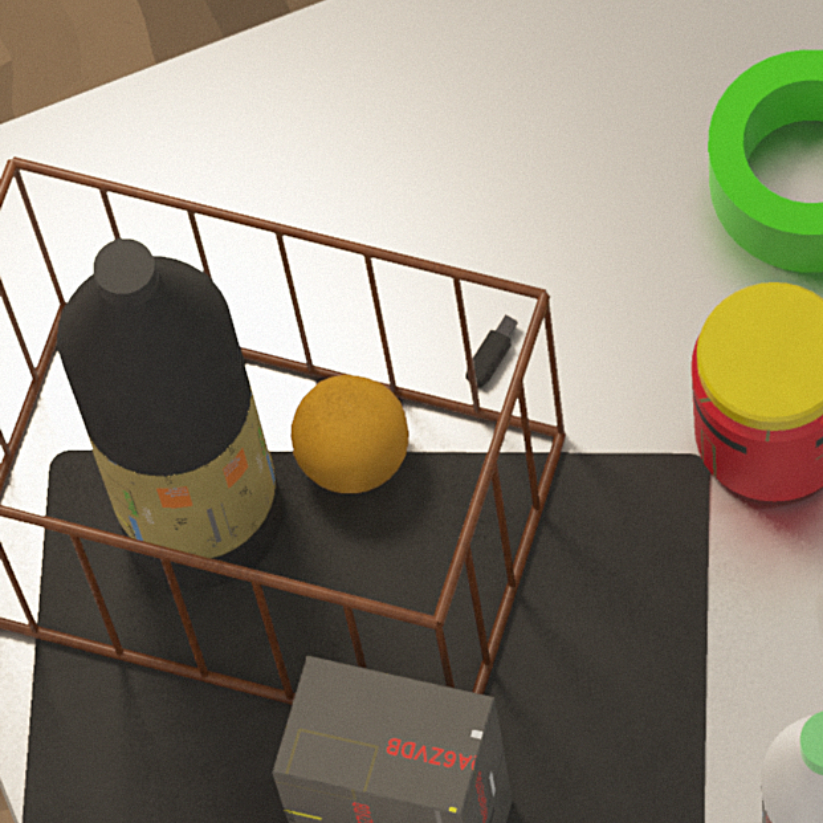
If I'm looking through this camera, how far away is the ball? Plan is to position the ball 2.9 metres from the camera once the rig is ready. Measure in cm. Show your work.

Actual size ≈ 6.3 cm
Opposite edges: (290, 434), (408, 434)
Size in pixels = 408 - 290 = 118 px
Focal length ≈ 4500 px
Depth = focal length × actual size / size in pixels = 4500 × 6.3 / 118 = 240.3 cm
